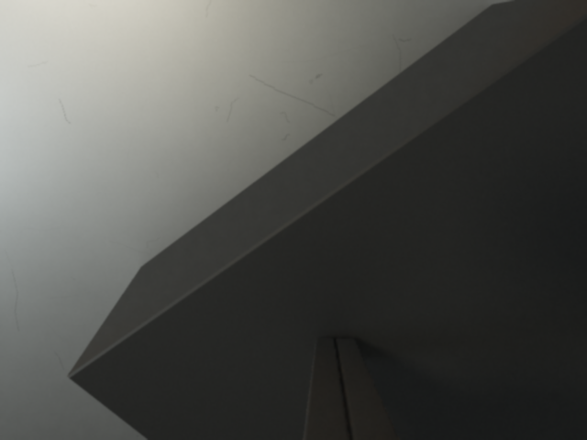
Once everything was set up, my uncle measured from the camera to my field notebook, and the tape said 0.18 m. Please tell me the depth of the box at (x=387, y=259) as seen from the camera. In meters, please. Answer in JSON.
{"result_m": 0.128}
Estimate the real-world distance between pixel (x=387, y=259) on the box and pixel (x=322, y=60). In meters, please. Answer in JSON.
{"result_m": 0.098}
